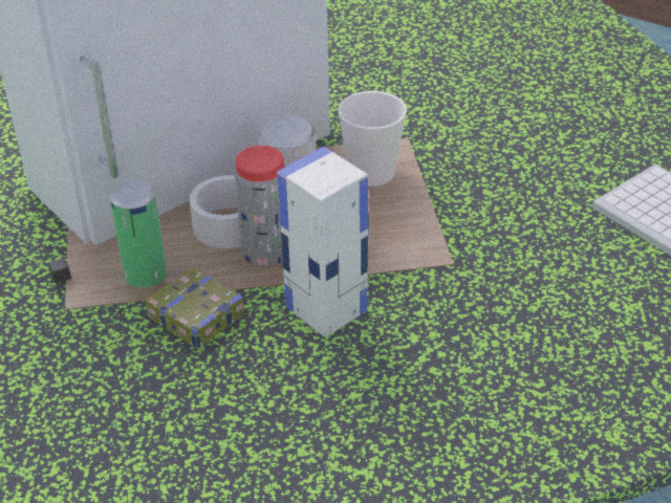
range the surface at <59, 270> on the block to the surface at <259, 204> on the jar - 27 cm
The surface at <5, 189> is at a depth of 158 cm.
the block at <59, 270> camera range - 141 cm
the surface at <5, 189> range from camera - 158 cm
